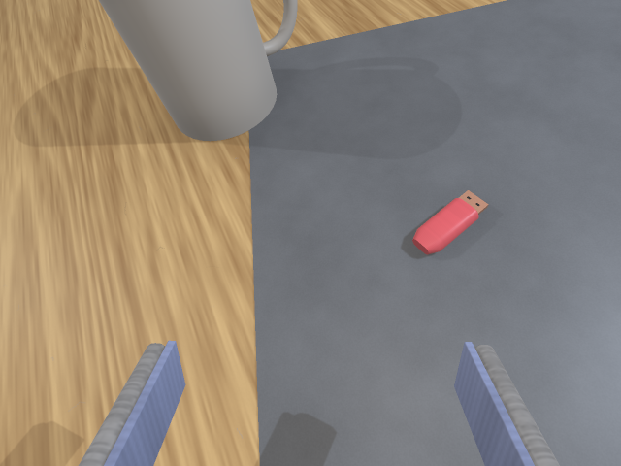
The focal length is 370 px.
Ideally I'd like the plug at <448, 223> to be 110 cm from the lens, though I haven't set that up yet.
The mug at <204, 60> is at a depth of 22.5 cm.
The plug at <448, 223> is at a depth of 19.7 cm.
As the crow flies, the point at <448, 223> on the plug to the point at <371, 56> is 17.3 cm.
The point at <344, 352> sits 18.1 cm from the camera.
